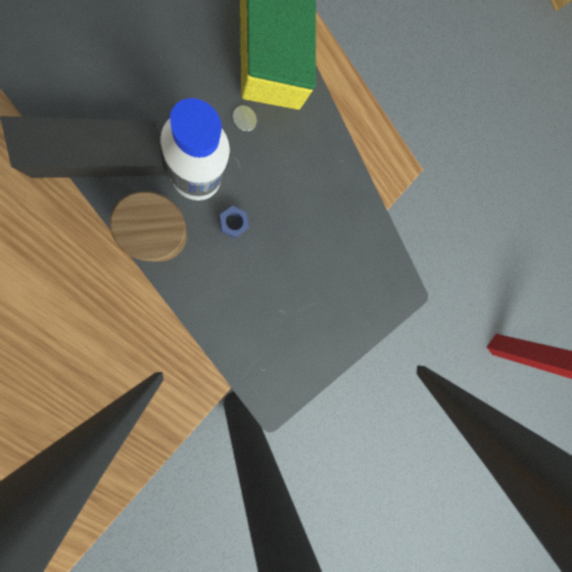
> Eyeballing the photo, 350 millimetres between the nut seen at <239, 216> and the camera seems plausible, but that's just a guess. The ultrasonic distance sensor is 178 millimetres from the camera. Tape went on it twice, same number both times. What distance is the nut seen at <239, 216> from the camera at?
269 millimetres
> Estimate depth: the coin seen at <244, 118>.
270 millimetres
